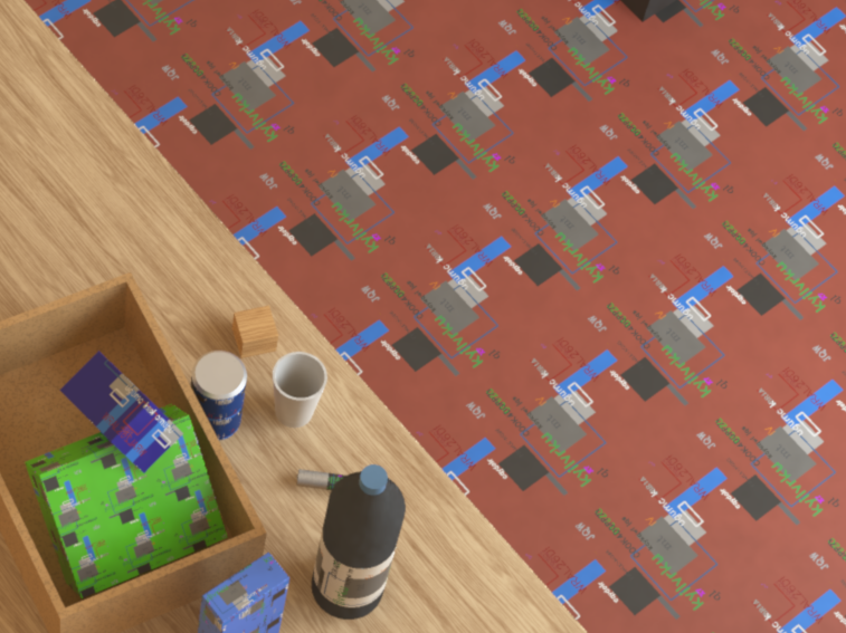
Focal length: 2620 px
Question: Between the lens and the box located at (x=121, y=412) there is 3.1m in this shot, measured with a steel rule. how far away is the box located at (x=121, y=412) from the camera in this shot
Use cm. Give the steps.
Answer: Depth ≈ 310.0 cm, as given
There's nothing to calculate: the depth is 310.0 cm.
